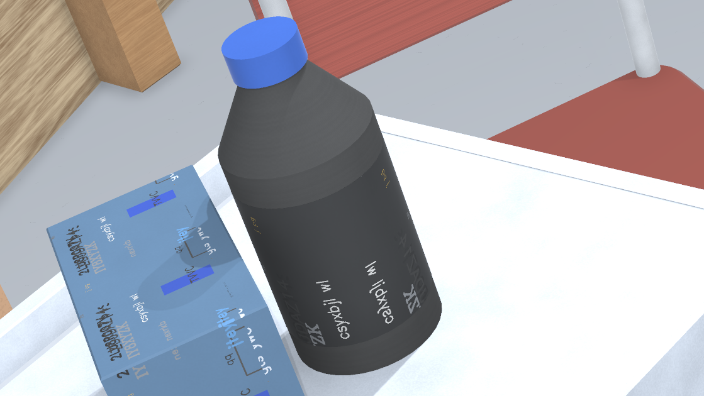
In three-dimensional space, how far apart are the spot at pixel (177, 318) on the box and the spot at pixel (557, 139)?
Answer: 149.9 cm
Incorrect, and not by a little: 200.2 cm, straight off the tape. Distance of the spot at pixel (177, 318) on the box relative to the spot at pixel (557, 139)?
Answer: 200.2 cm
